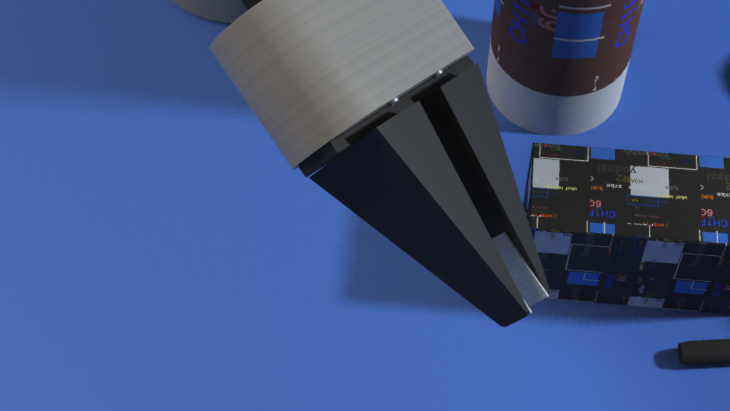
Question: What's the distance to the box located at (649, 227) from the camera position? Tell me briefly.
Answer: Around 72.5 cm.

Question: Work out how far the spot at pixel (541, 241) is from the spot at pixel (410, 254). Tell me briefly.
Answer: About 18.4 cm.

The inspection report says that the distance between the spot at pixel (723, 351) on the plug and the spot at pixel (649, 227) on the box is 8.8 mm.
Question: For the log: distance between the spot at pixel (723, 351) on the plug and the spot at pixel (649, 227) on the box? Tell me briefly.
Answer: Roughly 8.8 cm. The 8.8 mm figure must have the wrong number or unit.

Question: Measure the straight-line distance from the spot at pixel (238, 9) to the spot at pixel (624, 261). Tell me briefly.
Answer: It comes to 31.4 cm.

